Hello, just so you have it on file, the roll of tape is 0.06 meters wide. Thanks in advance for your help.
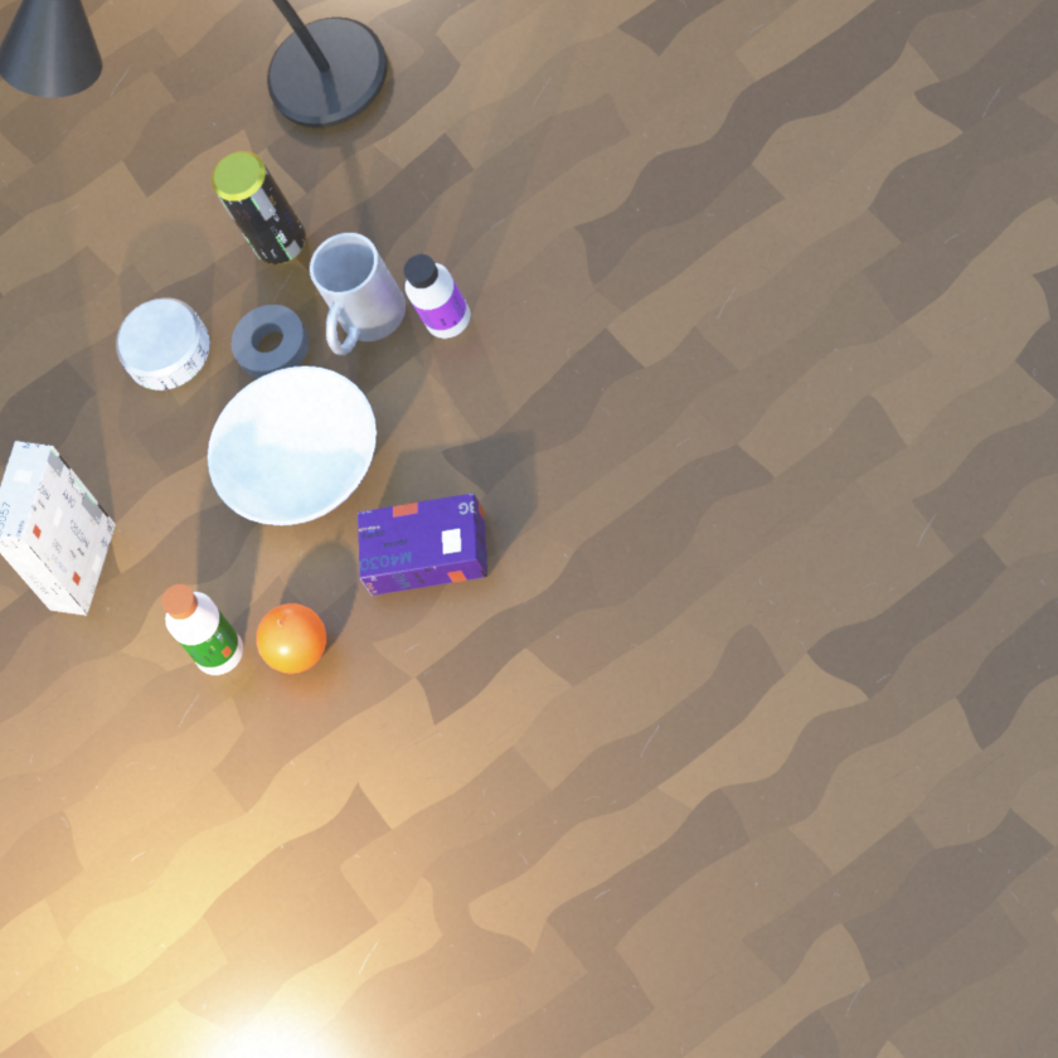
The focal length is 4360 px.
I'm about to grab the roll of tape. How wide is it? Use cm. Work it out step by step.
True span ≈ 6.0 cm (given)
There's nothing to calculate: the width is 6.0 cm.
